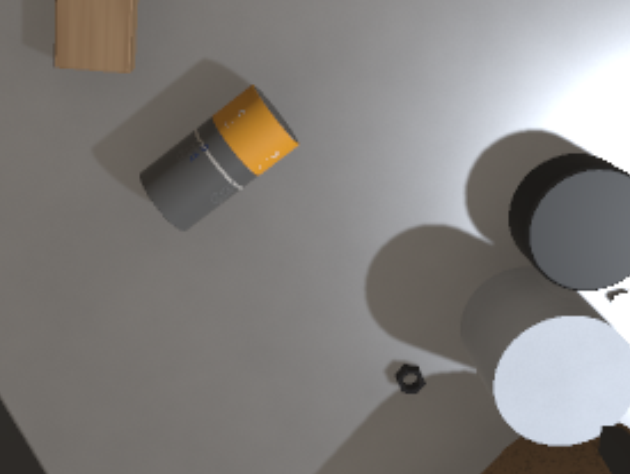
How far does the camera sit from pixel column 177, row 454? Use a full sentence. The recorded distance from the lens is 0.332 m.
The depth of pixel column 177, row 454 is 0.332 m.

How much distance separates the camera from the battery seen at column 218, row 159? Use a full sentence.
The camera sees the battery seen at column 218, row 159 at a depth of 0.268 m.

